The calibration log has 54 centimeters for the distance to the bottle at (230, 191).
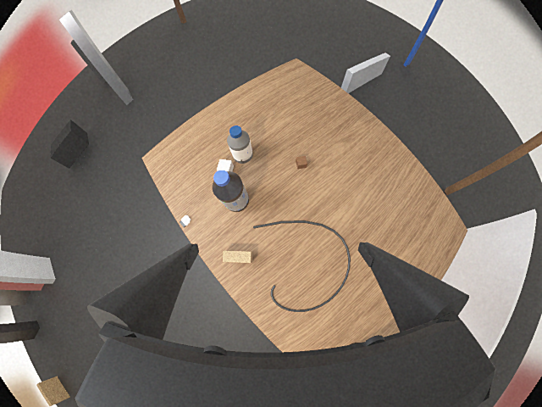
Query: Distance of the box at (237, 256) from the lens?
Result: That's 61.8 centimeters.
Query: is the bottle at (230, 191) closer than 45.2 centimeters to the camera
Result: no
